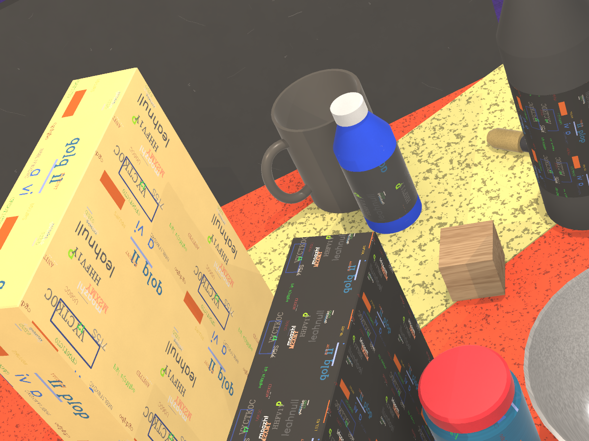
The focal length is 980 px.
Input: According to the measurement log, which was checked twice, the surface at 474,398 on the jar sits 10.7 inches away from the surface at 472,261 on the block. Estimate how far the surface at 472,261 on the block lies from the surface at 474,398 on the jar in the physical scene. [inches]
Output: Straight line: 10.7 inches.
